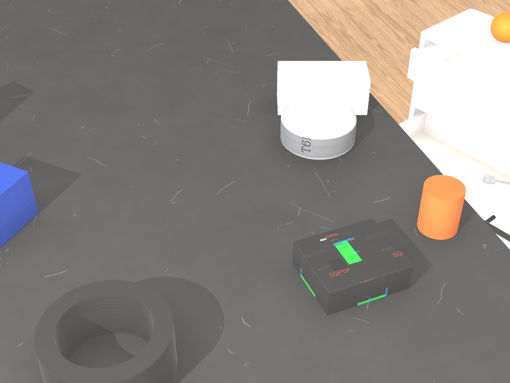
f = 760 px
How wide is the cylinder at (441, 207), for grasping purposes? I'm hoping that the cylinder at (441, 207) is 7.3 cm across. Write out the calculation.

Distance from the camera ≈ 72.7 cm
Opposite edges: (420, 203), (461, 211)
Span in the image = √((461 − 420)² + (211 − 203)²) = 42 px
Real span = distance from the camera × span in the image / focal length = 72.7 × 42 / 760 = 4.0 cm
